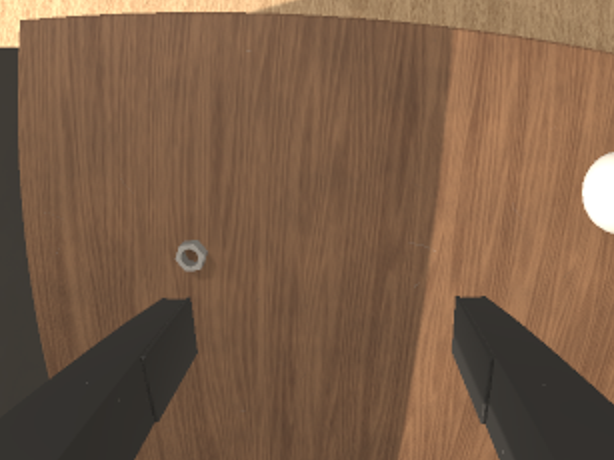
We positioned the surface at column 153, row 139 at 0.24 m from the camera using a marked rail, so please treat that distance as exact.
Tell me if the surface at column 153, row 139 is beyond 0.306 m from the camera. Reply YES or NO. NO.
